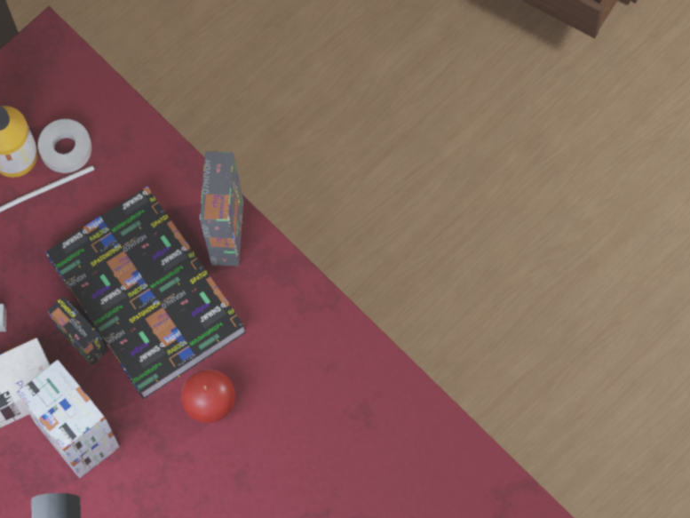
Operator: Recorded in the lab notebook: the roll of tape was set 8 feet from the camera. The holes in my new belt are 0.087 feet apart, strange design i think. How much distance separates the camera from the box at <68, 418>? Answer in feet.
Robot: 7.3
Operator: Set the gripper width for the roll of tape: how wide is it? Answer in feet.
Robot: 0.2
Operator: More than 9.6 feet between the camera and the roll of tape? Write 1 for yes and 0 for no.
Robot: 0
